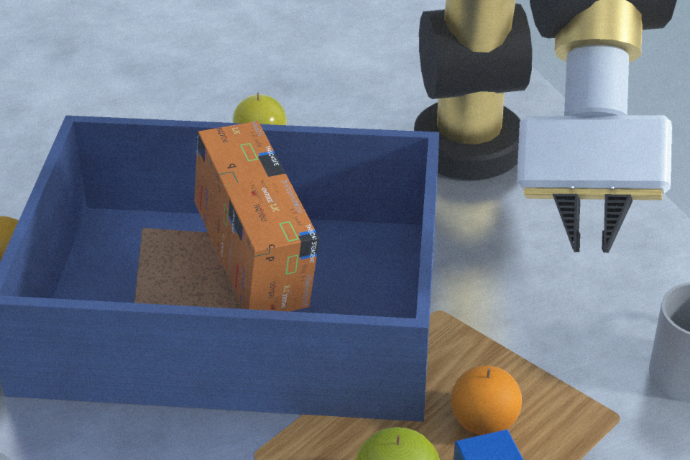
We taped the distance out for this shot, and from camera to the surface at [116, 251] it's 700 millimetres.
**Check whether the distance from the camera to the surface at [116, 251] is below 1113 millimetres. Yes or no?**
yes

